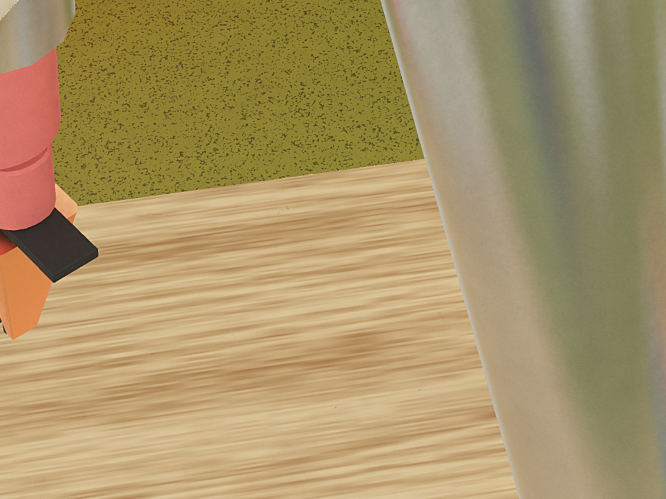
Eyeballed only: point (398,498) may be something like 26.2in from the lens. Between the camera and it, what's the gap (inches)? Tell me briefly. 35.5in.
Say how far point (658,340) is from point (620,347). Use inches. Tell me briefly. Around 0.6in.
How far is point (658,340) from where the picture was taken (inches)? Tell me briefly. 16in, roughly.
